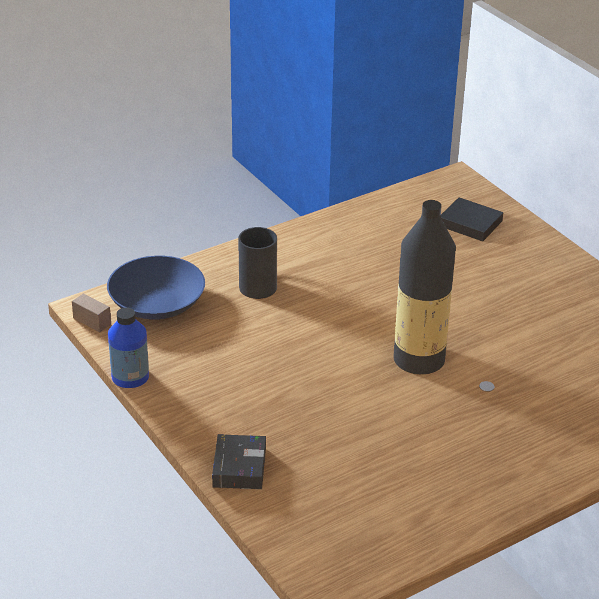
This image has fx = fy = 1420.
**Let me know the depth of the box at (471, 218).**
About 2.7 metres

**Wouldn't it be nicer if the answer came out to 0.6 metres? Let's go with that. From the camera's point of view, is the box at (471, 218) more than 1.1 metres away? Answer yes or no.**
Yes

